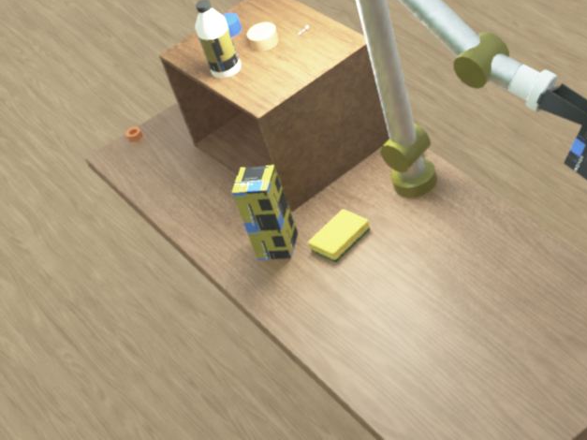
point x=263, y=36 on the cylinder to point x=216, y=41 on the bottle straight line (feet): 0.4
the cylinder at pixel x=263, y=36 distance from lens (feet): 10.8
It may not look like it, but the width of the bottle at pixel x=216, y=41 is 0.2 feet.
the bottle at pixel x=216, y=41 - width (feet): 0.2
